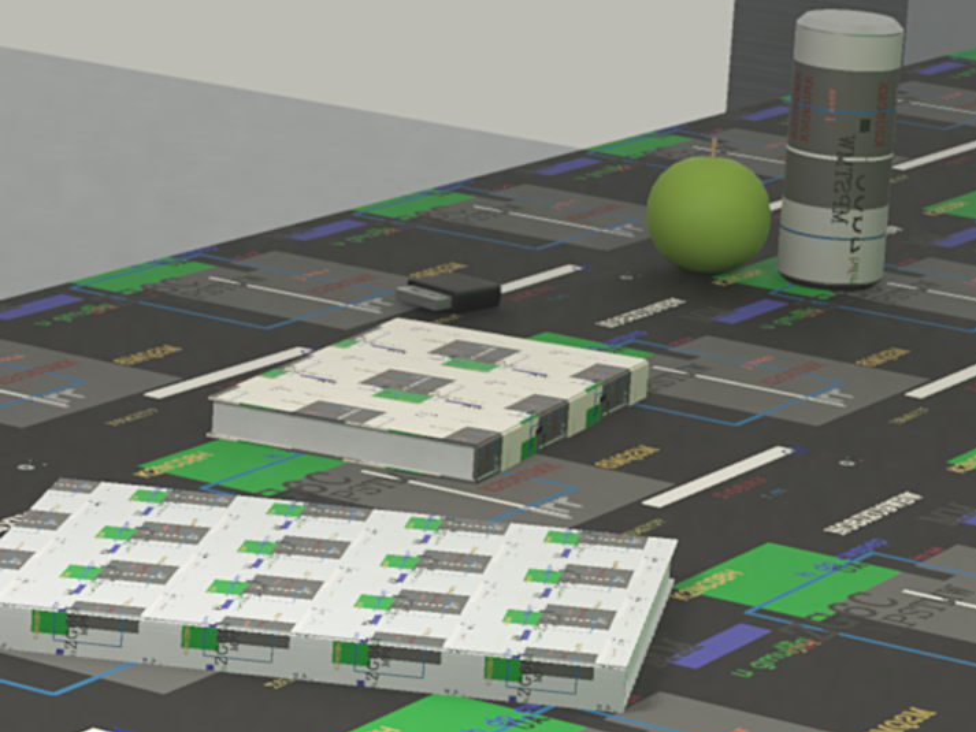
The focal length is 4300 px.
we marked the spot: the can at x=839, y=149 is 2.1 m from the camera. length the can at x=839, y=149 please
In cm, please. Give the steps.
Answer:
Depth ≈ 210.0 cm (from the question)
Edges: (828, 289), (851, 11)
Apparent span = √((851 - 828)² + (289 - 11)²) = 279 px
Physical span = depth × apparent span / focal length = 210.0 × 279 / 4300 = 13.6 cm
